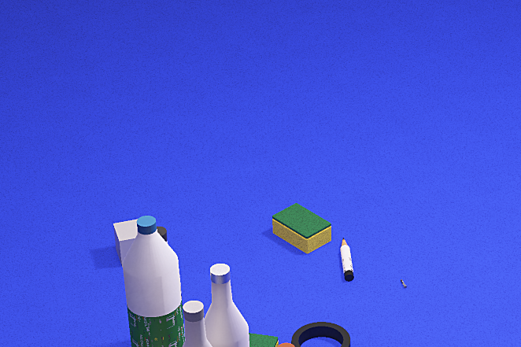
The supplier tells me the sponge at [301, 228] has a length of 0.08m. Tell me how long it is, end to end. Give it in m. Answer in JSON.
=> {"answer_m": 0.08}
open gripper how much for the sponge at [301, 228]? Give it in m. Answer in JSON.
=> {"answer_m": 0.05}
